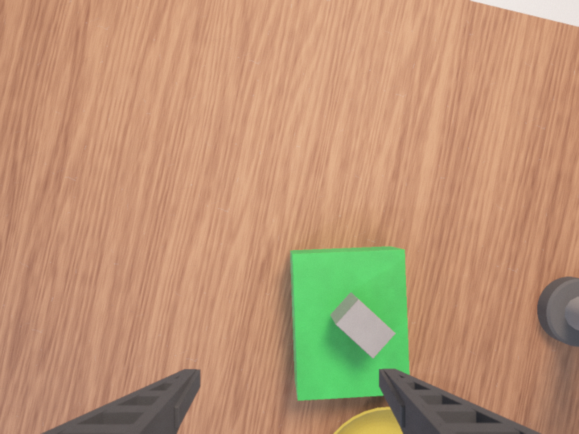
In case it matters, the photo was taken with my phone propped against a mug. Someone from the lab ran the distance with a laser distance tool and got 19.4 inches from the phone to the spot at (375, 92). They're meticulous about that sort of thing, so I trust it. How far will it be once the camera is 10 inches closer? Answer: 9.4 inches
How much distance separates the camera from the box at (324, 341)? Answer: roughly 17 inches
